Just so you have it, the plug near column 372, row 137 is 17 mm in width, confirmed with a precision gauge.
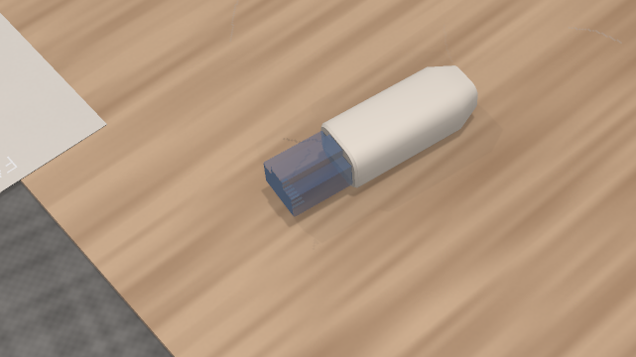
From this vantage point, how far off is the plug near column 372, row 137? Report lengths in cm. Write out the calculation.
Physical size ≈ 1.7 cm (given)
Opposite edges: (355, 106), (390, 168)
Size in pixels = sqrt((390 - 355)^2 + (168 - 106)^2) = 71 px
Focal length ≈ 1230 px
Depth = focal length * physical size / size in pixels = 1230 * 1.7 / 71 = 29.5 cm
